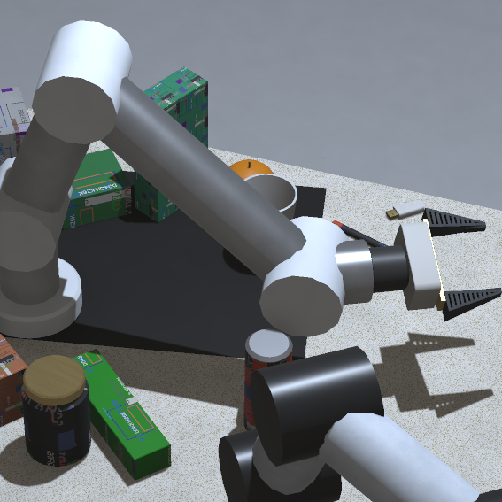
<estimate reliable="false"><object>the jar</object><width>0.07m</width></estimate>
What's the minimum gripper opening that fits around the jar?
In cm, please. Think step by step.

Depth ≈ 250.0 cm
Edge pixels: (23, 413), (88, 408)
Span in the image = √((88 - 23)² + (413 - 408)²) = 65 px
Focal length ≈ 2250 px
Actual span = depth × span in the image / focal length = 250.0 × 65 / 2250 = 7.2 cm
